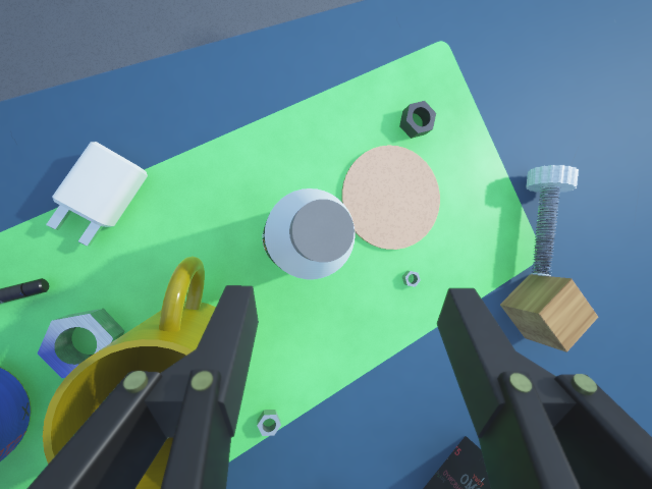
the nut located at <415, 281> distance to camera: 28 centimetres
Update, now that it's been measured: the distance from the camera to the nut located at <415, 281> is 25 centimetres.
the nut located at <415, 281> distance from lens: 25 centimetres
